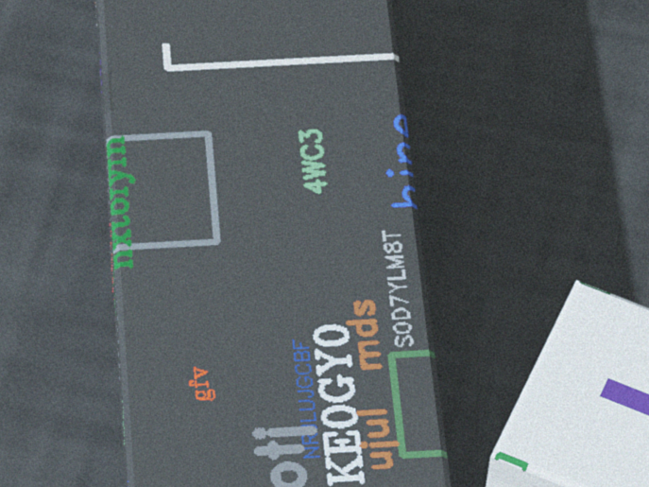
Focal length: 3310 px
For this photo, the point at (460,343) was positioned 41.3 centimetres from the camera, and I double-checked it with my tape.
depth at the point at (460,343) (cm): 41.3
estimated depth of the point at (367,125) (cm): 39.3
